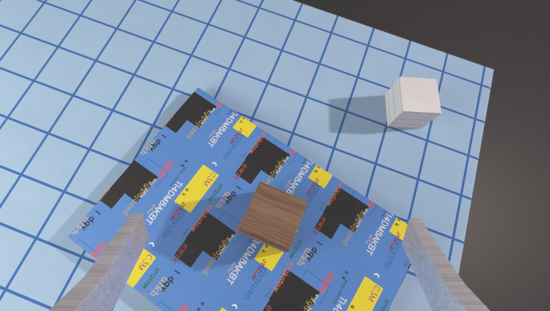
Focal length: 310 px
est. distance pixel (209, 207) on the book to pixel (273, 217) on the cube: 6.4 cm
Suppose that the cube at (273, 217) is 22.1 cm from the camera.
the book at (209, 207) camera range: 25.8 cm
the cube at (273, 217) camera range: 22.1 cm
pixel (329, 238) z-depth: 25.6 cm
